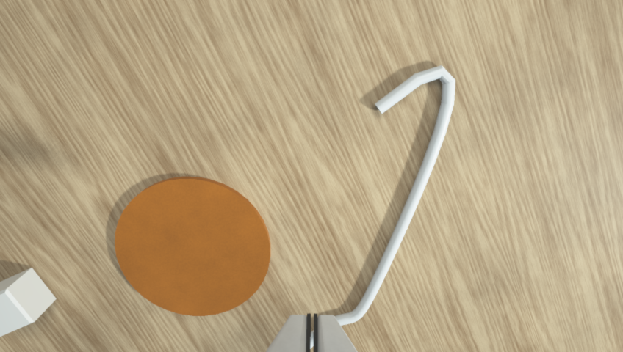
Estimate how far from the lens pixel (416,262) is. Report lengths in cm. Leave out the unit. 23.8
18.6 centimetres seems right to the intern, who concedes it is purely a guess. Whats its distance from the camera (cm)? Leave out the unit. 23.8
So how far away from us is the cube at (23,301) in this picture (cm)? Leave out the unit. 22
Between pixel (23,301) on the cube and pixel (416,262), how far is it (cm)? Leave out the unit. 21.7
